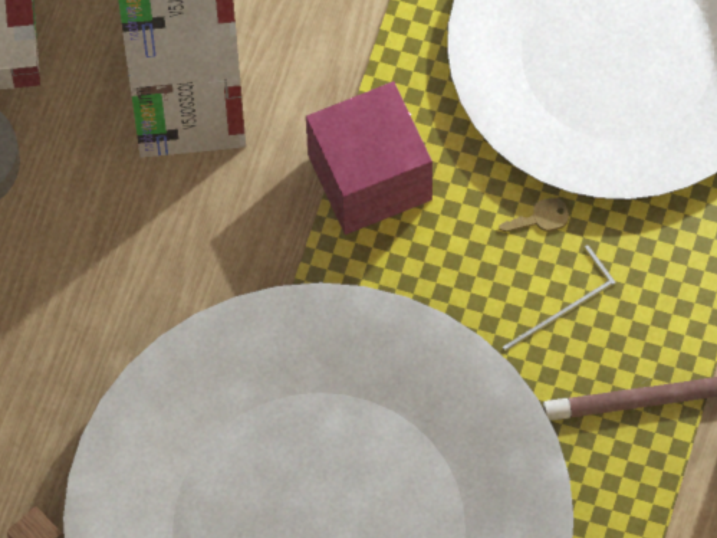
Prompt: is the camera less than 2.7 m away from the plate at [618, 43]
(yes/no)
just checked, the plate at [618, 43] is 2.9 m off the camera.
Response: no

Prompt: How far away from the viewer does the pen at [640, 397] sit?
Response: 2.8 m

